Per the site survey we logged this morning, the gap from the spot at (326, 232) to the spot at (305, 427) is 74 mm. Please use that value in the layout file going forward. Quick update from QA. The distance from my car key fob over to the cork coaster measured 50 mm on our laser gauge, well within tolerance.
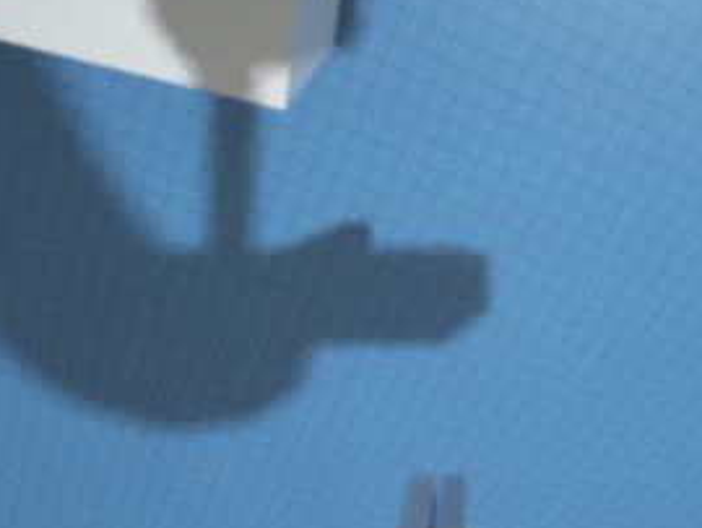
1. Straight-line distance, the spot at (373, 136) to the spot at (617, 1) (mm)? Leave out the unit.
72
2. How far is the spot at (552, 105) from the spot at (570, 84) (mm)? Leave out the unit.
7
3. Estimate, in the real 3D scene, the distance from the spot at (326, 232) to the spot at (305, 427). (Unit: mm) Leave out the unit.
74
